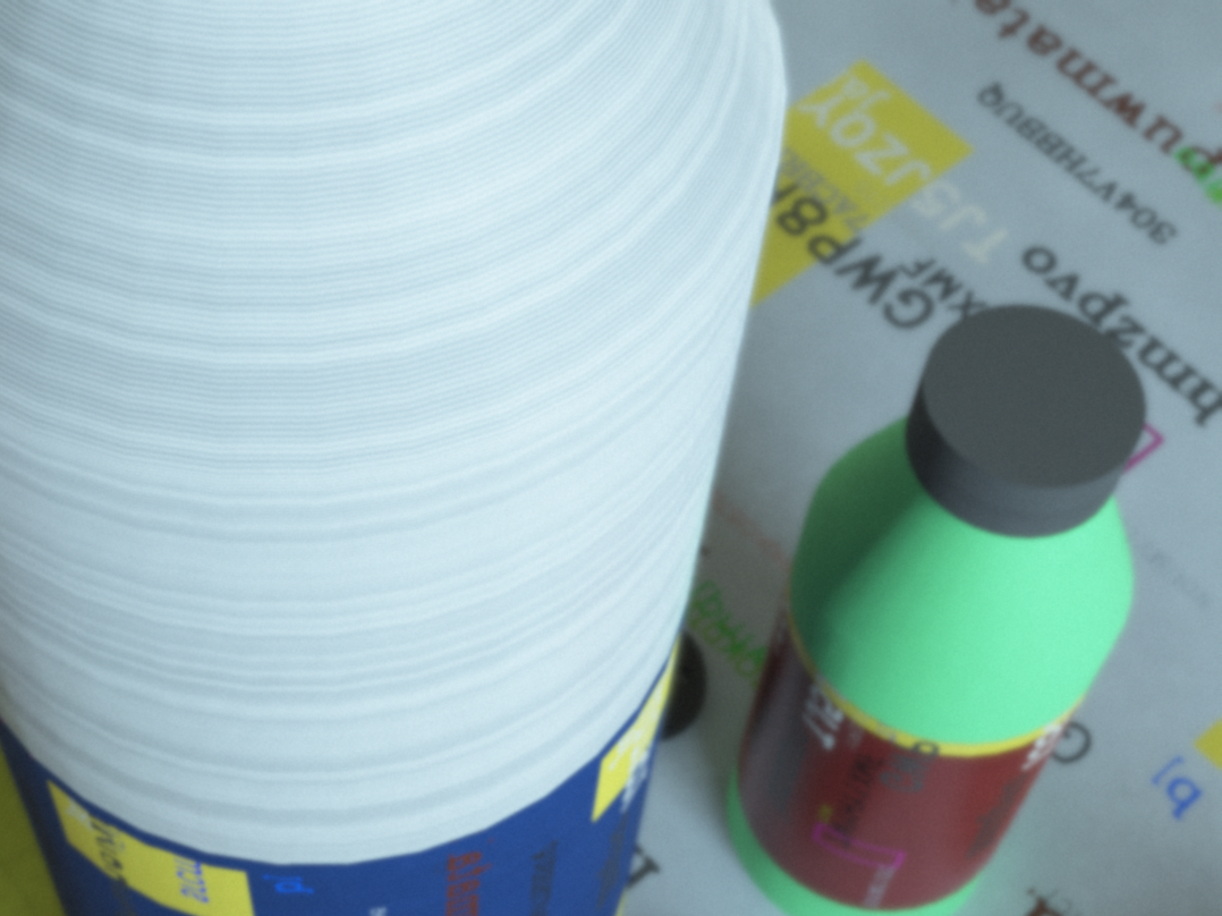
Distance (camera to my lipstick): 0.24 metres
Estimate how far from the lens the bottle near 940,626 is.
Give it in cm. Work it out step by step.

Physical span ≈ 4.8 cm
Opposite edges: (798, 543), (1081, 698)
Span in pixels = sqrt((1081 - 798)^2 + (698 - 543)^2) = 323 px
Focal length ≈ 2170 px
Distance from the camera = focal length * physical span / span in pixels = 2170 * 4.8 / 323 = 32.2 cm
